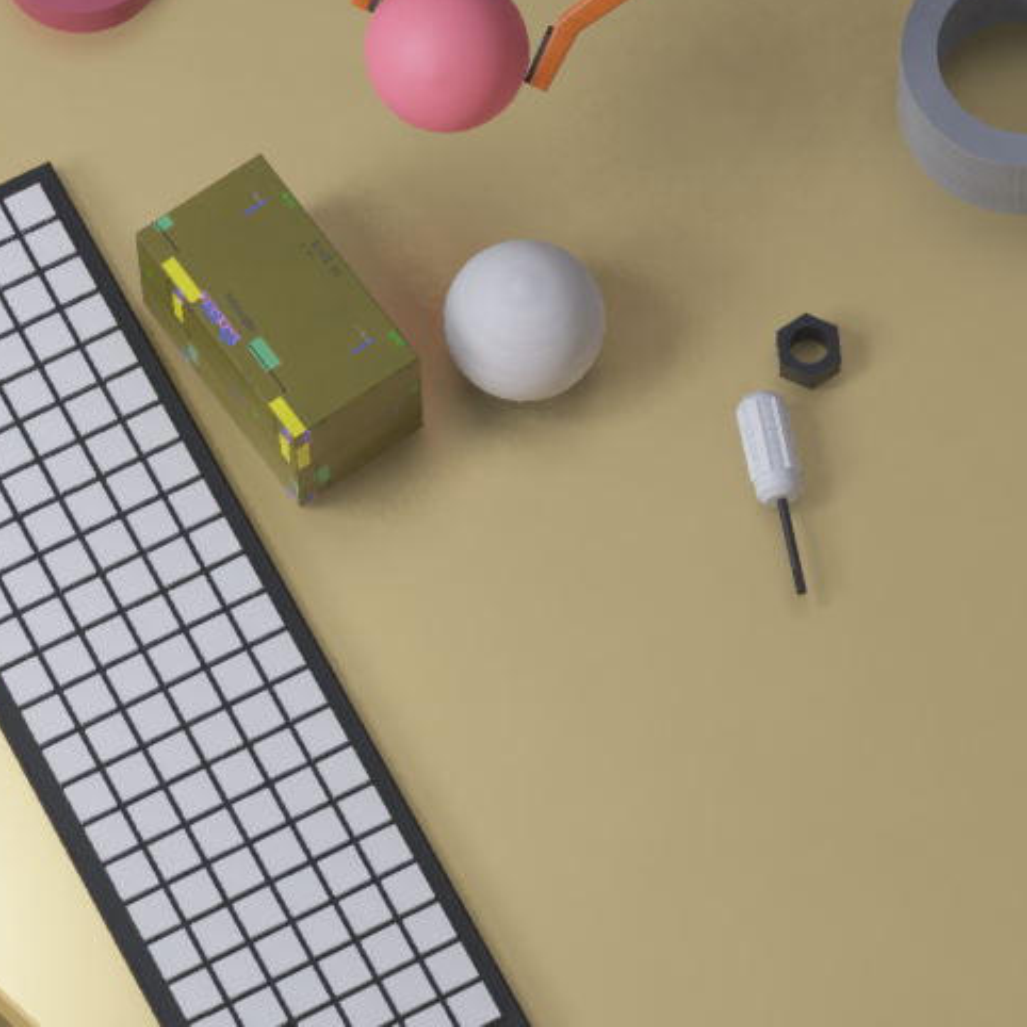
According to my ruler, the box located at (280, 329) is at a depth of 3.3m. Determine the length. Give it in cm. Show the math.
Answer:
Distance from the camera ~ 330.0 cm (given)
Opposite edges: (183, 202), (376, 455)
Size in pixels = sqrt((376 - 183)**2 + (455 - 202)**2) = 318 px
Focal length ~ 8030 px
True size = distance from the camera * size in pixels / focal length = 330.0 * 318 / 8030 = 13.1 cm
